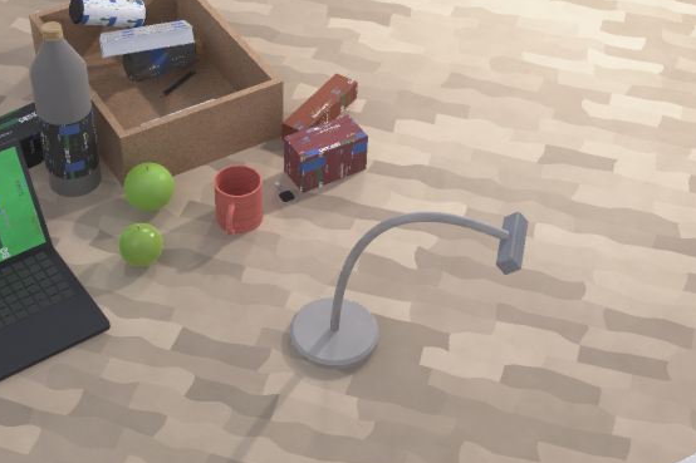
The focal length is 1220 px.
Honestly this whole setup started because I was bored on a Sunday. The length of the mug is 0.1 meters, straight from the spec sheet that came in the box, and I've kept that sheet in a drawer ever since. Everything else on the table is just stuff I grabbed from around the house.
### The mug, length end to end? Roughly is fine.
0.1 meters

